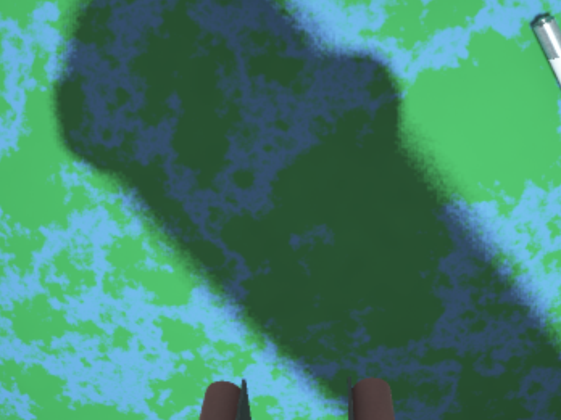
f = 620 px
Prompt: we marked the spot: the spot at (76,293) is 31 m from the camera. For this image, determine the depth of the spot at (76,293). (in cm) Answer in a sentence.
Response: About 31.2 cm, going by the photo. Is 31 m a typo?

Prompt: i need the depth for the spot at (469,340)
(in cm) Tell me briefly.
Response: 31 cm from the camera.

